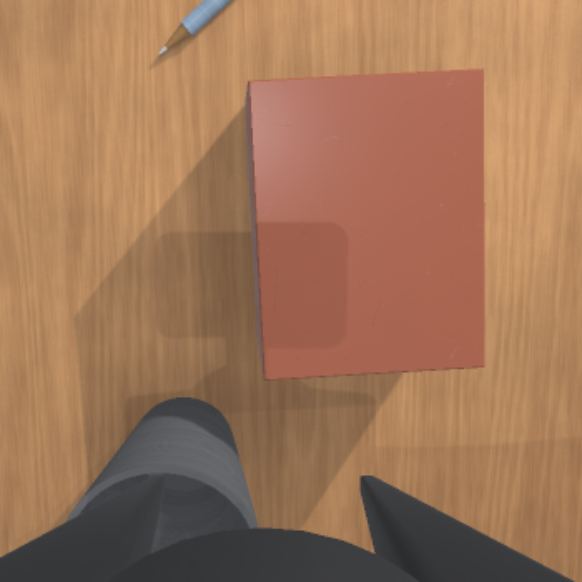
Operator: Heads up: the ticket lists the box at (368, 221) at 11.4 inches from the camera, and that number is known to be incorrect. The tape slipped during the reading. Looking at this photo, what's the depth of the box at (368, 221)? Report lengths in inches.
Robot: 10 inches
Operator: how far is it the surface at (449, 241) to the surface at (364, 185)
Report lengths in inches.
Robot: 1.7 inches
